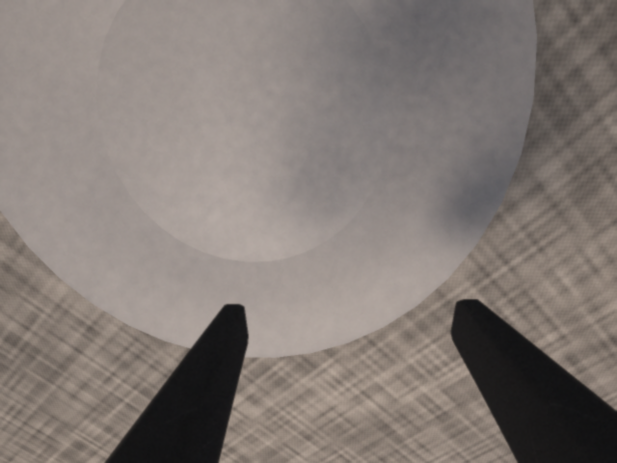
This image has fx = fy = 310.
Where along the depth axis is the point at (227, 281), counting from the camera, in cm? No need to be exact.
17 cm
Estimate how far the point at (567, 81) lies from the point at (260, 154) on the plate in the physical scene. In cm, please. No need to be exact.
14 cm
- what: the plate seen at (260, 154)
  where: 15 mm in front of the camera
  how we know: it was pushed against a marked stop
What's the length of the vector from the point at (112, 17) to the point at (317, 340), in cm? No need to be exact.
18 cm
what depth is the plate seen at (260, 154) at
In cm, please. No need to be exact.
About 15 cm, going by the photo. Is 15 mm a typo?
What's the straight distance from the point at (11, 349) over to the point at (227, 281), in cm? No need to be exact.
17 cm
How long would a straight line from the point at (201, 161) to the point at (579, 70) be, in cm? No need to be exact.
18 cm
